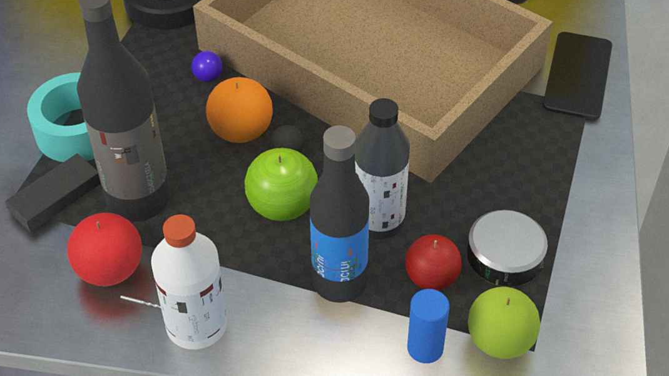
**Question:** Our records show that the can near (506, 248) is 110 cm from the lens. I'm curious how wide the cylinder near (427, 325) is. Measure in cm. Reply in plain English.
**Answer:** The physical width of the cylinder near (427, 325) comes out to 3.6 cm.

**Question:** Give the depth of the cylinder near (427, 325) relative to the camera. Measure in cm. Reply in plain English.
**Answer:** The z-distance from the camera to the cylinder near (427, 325) is 99.4 cm.

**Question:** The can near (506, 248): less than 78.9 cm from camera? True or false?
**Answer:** False.

